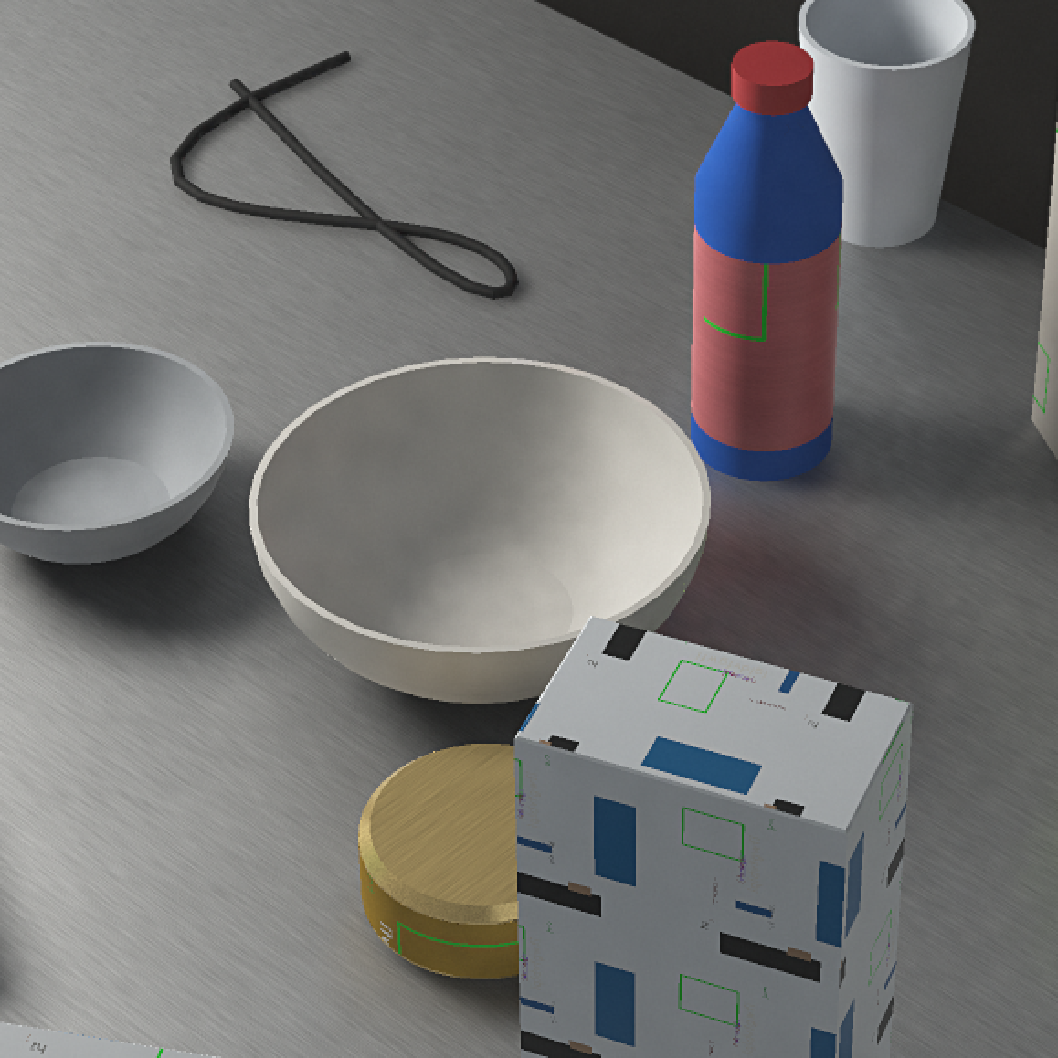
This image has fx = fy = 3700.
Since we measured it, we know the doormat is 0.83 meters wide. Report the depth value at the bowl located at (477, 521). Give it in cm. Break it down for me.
Actual size ≈ 16.6 cm
Endpoints: (251, 529), (706, 529)
Apparent size = 706 − 251 = 455 px
Distance from the camera = focal length × actual size ÷ apparent size = 3700 × 16.6 ÷ 455 = 135.0 cm
